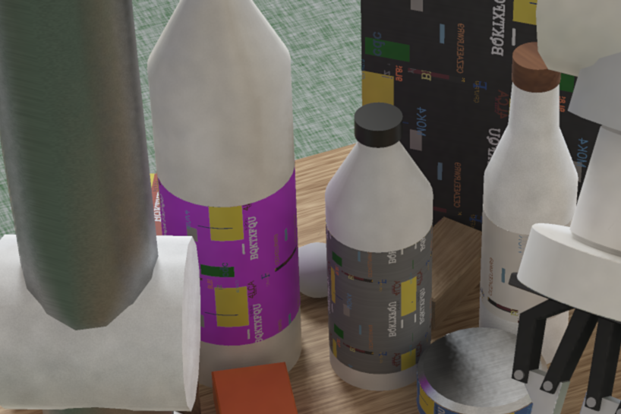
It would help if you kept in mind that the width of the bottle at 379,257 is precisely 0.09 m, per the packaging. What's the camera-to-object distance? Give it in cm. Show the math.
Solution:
Physical size = 9.0 cm (as stated)
Opposite edges: (326, 246), (432, 246)
Size in pixels = 432 - 326 = 106 px
Focal length ≈ 2160 px
Depth = focal length * physical size / size in pixels = 2160 * 9.0 / 106 = 183.4 cm
